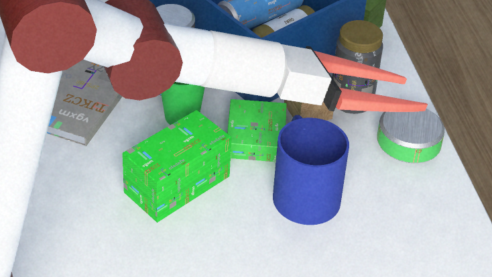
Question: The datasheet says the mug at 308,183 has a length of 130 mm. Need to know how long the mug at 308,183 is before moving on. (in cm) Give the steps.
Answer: Physical size = 13.0 cm (as stated)
No estimate is needed, so the answer is 13.0 cm.
